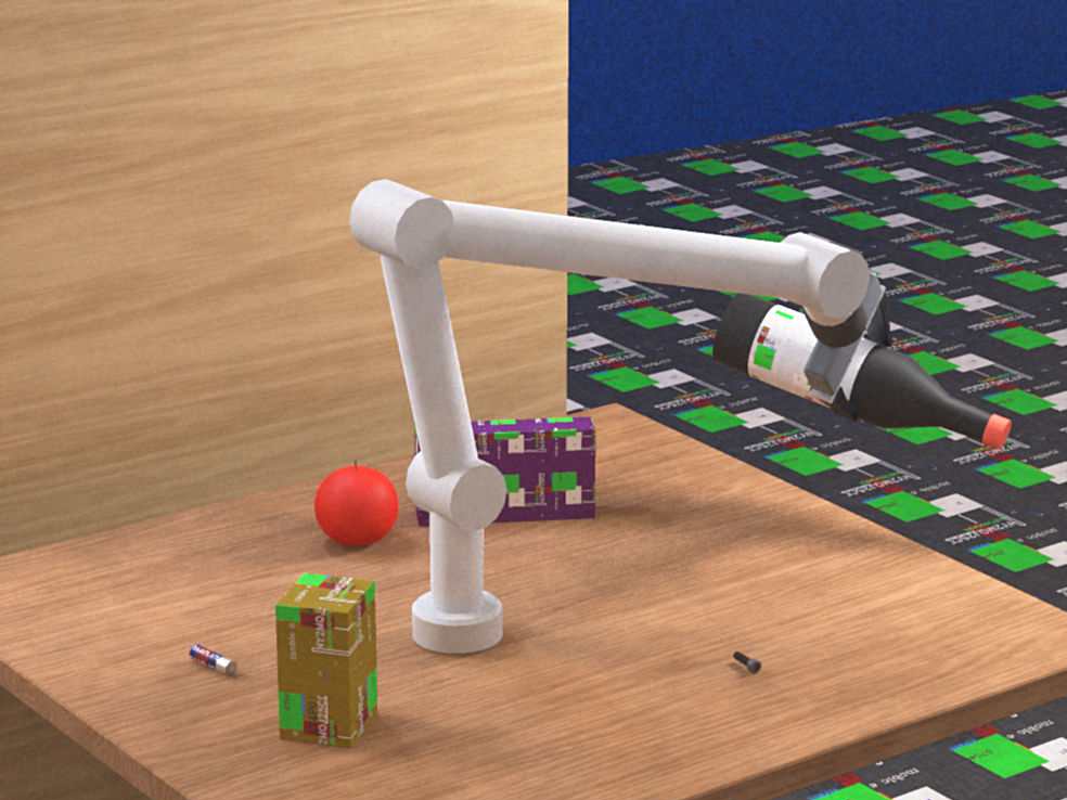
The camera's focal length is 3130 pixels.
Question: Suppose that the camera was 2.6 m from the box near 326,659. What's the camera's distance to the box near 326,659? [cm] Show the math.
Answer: Depth = 260.0 cm, as given
Answer: 260.0 cm
